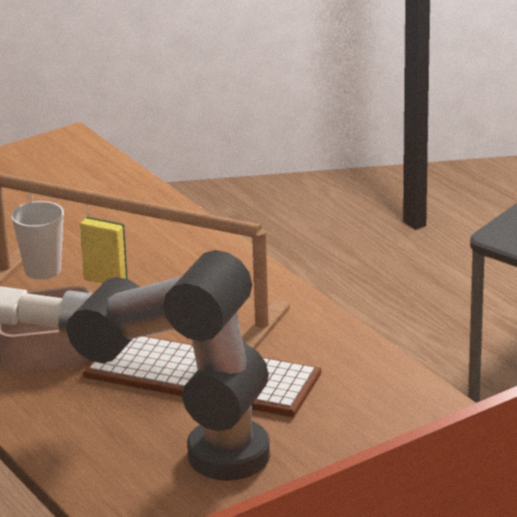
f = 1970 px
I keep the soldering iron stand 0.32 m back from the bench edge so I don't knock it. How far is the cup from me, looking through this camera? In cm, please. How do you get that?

Real span ≈ 13.3 cm
Edges: (37, 202), (37, 279)
Apparent span = 279 − 202 = 77 px
Distance from the camera = focal length × real span / apparent span = 1970 × 13.3 / 77 = 340.3 cm
